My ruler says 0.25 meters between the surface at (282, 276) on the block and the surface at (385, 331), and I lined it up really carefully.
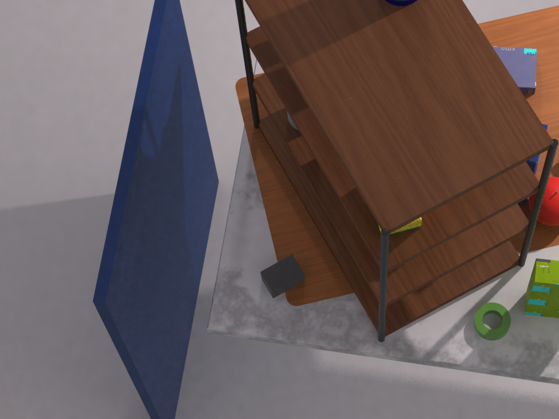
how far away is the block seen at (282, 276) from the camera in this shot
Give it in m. 3.85
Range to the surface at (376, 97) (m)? 3.27
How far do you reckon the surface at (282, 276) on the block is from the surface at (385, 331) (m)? 0.25
